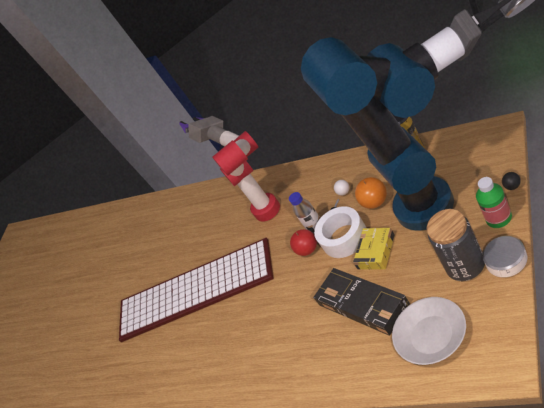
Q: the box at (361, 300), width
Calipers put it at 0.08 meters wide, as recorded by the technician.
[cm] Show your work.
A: Real size ≈ 8.0 cm, as given
There's nothing to calculate: the width is 8.0 cm.
